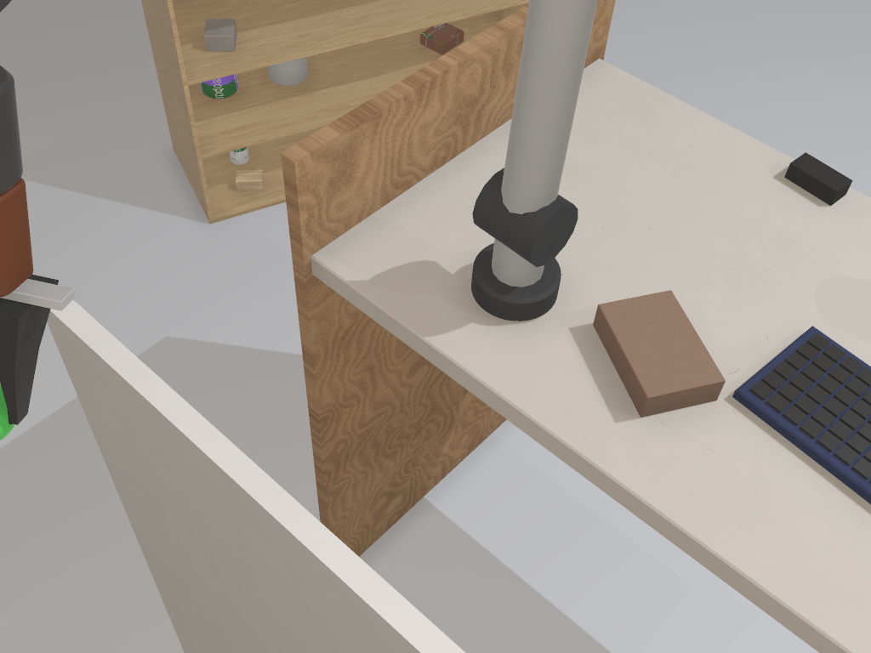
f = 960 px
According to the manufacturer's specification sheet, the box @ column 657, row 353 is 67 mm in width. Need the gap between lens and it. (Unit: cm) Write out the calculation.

Real size ≈ 6.7 cm (as stated)
Opposite edges: (617, 372), (696, 332)
Size in the image = sqrt((696 - 617)^2 + (372 - 332)^2) = 89 px
Distance from the camera = focal length * real size / size in the image = 960 * 6.7 / 89 = 72.3 cm
